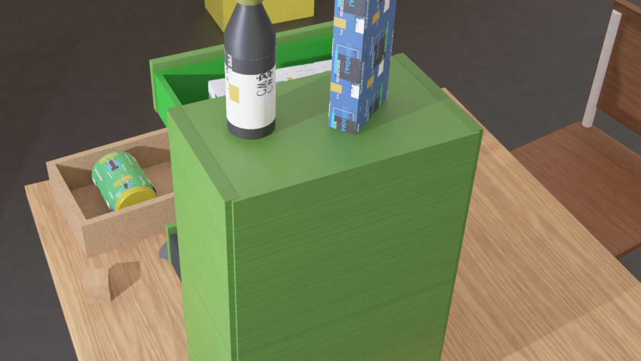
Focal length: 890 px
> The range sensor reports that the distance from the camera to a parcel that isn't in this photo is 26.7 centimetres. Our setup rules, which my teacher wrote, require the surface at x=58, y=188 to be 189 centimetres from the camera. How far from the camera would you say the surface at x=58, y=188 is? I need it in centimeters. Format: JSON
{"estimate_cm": 160.4}
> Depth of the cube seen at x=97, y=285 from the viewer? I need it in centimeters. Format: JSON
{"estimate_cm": 145.2}
